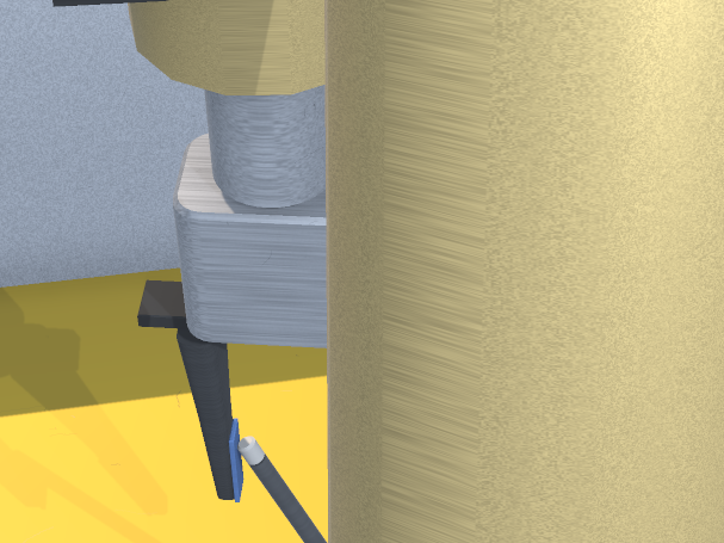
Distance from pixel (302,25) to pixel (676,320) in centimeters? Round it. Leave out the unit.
23
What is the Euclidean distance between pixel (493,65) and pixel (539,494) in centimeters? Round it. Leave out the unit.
7
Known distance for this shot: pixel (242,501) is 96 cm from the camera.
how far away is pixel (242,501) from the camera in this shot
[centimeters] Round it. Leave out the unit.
96
